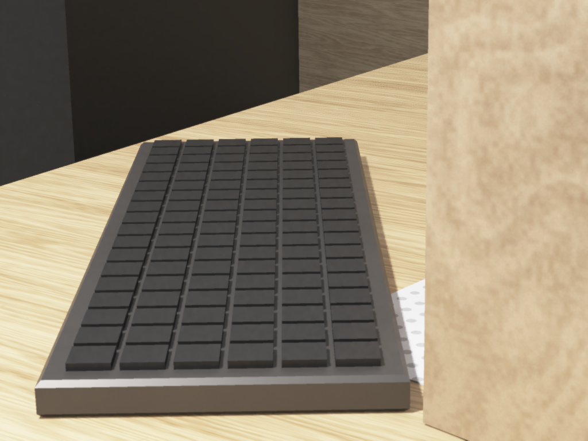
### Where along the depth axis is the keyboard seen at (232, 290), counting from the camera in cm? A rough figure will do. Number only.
55

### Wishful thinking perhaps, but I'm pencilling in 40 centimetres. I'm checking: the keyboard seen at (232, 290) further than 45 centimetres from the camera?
Yes.

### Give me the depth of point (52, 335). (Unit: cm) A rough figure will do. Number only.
55

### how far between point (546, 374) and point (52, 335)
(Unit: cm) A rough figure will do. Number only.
22

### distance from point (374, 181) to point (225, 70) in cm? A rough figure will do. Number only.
371

